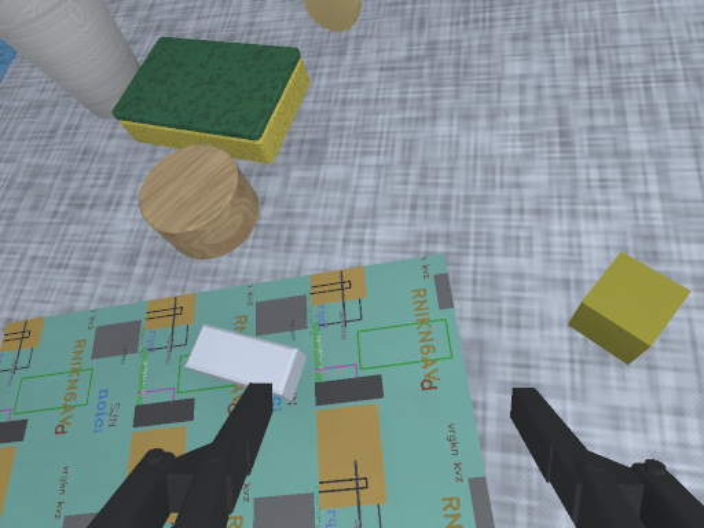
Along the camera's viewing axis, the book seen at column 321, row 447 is 0.19 m out.
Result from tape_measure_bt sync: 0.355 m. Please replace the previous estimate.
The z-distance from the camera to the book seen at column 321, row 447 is 0.355 m.
